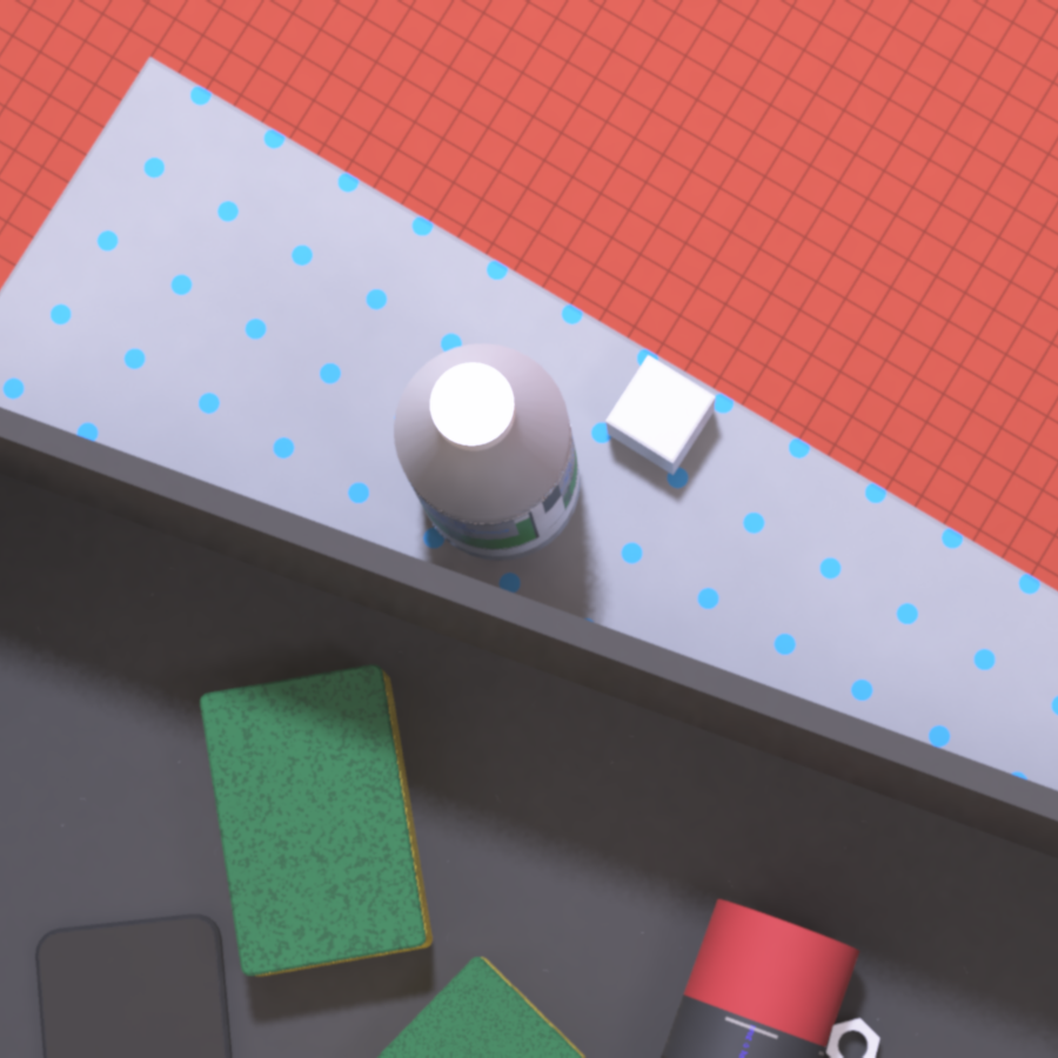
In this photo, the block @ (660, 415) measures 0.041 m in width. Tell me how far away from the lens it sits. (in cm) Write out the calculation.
True size = 4.1 cm (your figure)
Endpoints: (625, 392), (696, 437)
Size in the image = √((696 - 625)² + (437 - 392)²) = 84 px
Focal length ≈ 3210 px
Depth = focal length × true size / size in the image = 3210 × 4.1 / 84 = 156.7 cm
